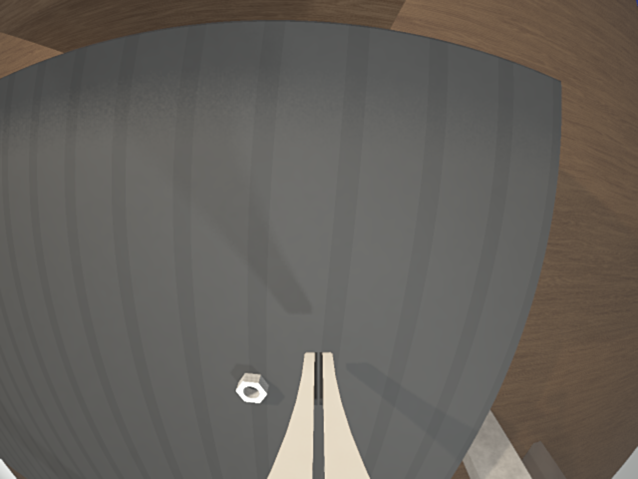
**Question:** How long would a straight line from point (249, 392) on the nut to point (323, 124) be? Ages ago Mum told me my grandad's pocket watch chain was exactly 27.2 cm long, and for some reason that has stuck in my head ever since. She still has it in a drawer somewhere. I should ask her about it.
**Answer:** about 15.6 cm

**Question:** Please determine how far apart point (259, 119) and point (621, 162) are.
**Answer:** about 179.7 cm

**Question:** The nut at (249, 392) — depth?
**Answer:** about 16.6 cm

